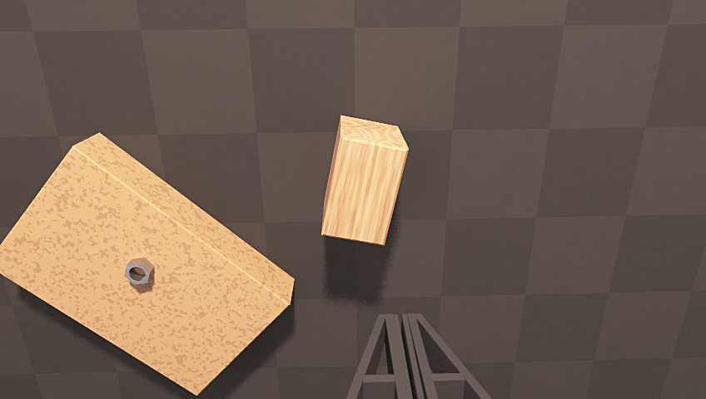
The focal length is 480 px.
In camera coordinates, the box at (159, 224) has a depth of 259mm.
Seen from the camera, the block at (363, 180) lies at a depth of 231mm.
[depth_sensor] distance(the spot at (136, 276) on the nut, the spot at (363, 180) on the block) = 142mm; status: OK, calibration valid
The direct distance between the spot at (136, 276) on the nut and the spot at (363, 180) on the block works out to 142mm.
